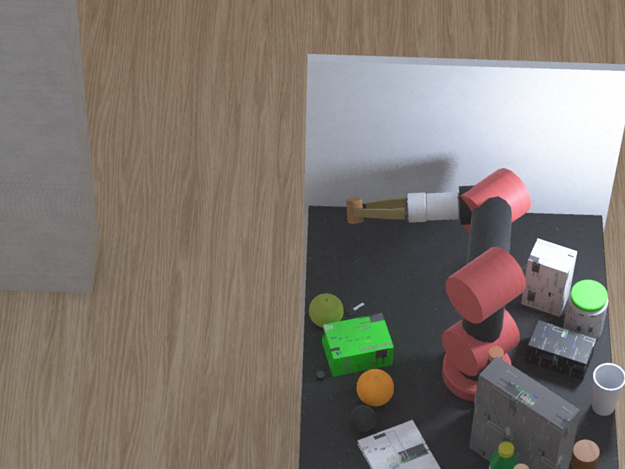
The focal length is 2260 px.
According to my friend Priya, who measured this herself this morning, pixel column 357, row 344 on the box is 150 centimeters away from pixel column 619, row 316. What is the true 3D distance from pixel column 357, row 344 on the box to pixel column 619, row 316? 150 centimeters
